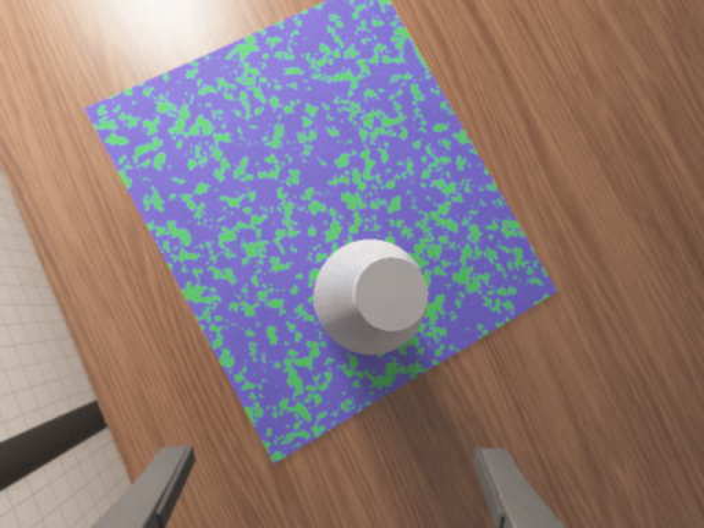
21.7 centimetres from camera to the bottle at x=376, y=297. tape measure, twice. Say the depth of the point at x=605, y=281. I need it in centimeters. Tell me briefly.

The camera is separated from the point at x=605, y=281 by 51 centimetres.

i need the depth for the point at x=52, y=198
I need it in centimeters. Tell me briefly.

The camera sees the point at x=52, y=198 at a depth of 45.5 centimetres.

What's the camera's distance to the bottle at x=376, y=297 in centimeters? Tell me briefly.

Relative to the camera, the bottle at x=376, y=297 sits at a depth of 21.7 centimetres.

